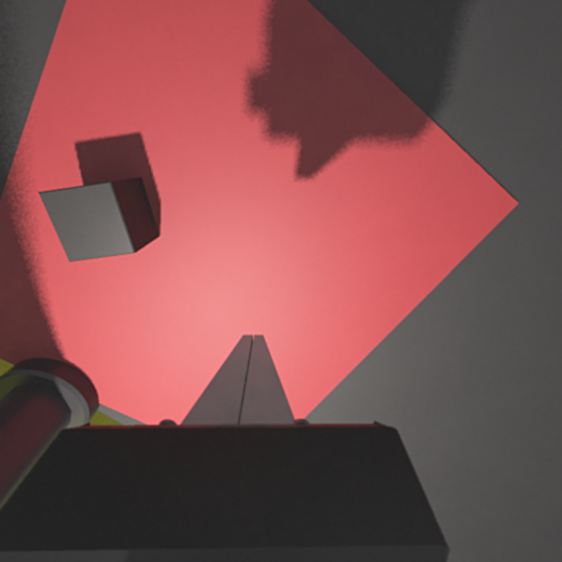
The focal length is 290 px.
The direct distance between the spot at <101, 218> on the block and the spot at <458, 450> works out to 43.1 centimetres.
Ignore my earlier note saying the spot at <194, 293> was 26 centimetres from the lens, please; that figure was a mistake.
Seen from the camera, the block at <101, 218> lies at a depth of 18.2 centimetres.
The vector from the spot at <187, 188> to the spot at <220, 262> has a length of 6.3 centimetres.
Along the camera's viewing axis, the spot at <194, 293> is 25.4 centimetres out.
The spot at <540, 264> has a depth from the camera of 25.1 centimetres.
